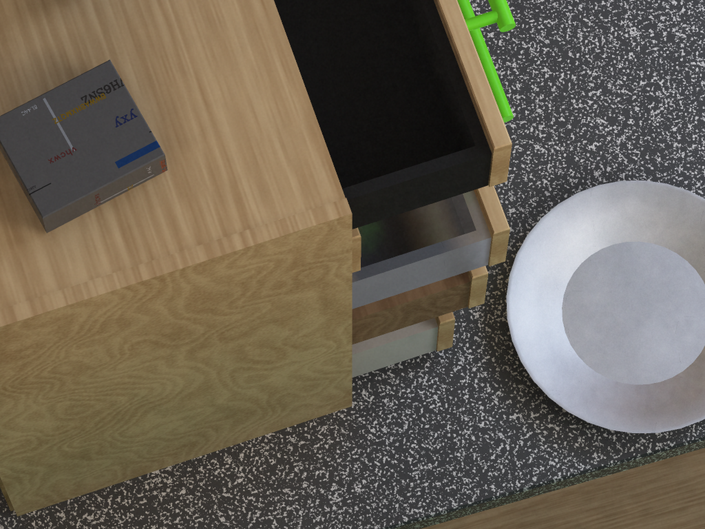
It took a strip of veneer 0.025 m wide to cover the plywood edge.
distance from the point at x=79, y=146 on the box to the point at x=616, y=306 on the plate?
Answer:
0.58 m
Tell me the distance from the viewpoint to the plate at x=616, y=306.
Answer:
2.29 m
